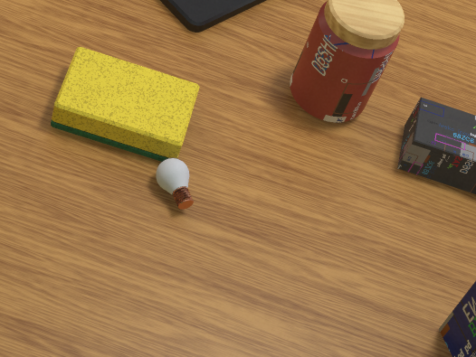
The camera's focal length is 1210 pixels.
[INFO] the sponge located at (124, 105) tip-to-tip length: 0.095 metres
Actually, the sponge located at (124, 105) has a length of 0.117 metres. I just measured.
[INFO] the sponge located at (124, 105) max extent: 0.117 metres
